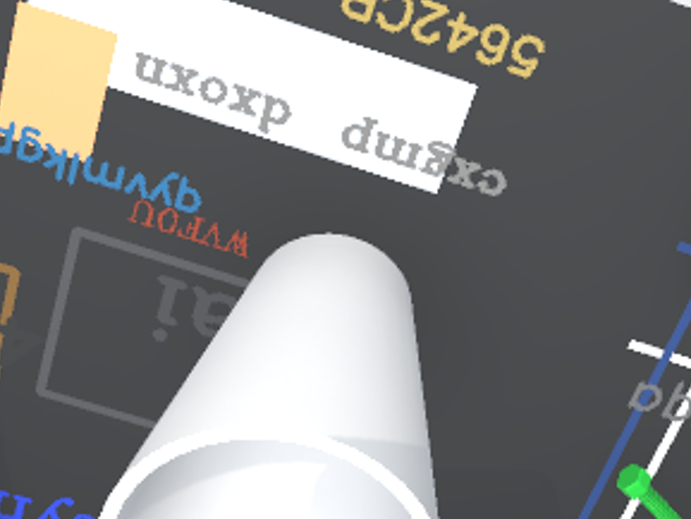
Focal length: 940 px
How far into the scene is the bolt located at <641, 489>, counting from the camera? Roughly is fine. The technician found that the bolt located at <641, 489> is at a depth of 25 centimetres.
25 centimetres
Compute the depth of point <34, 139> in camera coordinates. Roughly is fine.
23 centimetres
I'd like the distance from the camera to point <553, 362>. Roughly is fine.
24 centimetres
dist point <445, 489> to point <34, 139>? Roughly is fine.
14 centimetres
